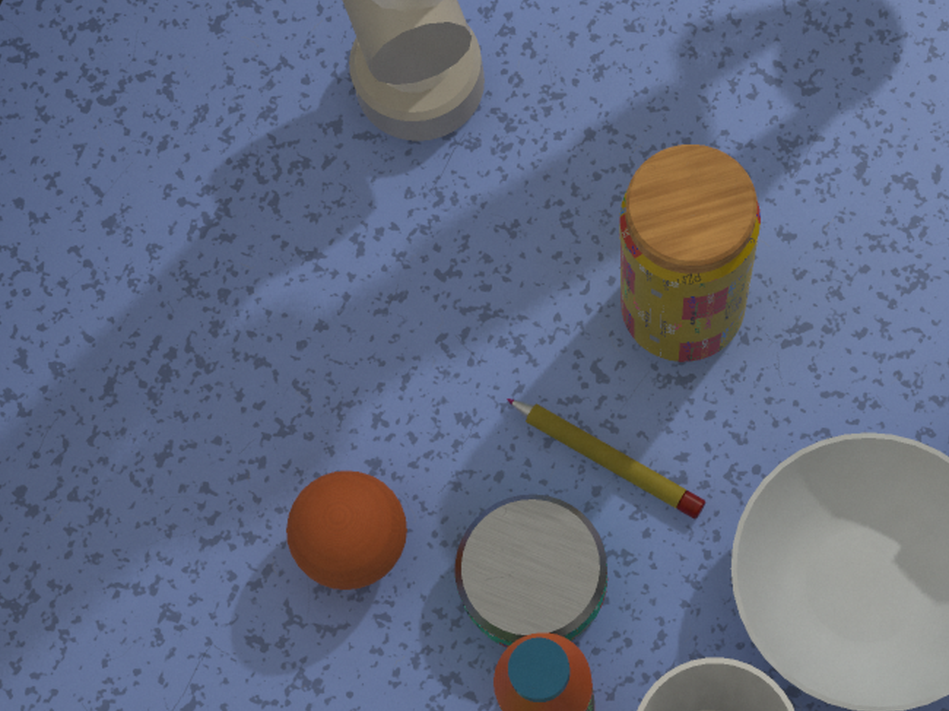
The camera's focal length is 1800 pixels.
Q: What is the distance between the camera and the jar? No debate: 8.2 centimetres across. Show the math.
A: True size = 8.2 cm (given)
Endpoints: (621, 253), (754, 253)
Apparent size = 754 - 621 = 133 px
Distance = focal length * true size / apparent size = 1800 * 8.2 / 133 = 111.0 cm
